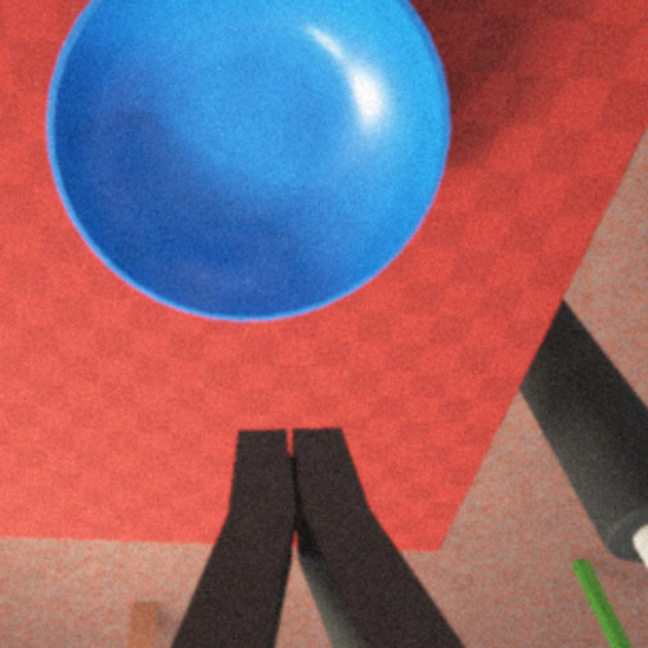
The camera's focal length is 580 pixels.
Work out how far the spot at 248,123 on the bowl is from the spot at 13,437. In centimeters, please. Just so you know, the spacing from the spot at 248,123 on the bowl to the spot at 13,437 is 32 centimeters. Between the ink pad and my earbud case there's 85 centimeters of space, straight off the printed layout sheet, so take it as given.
32 centimeters.
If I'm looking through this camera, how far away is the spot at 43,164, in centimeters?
31 centimeters.
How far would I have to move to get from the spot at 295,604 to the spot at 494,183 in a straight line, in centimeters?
230.6 centimeters.
